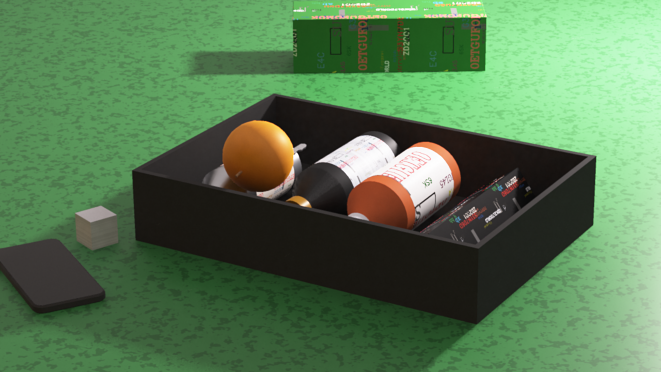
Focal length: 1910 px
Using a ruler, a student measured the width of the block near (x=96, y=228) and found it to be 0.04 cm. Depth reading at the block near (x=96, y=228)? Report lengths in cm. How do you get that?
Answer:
0.04 cm can't be right, so I'll go by the picture.
Actual span ≈ 4.2 cm
Edge pixels: (76, 233), (116, 222)
Span in the image = √((116 − 76)² + (233 − 222)²) = 41 px
Distance from the camera = focal length × actual span / span in the image = 1910 × 4.2 / 41 = 195.7 cm
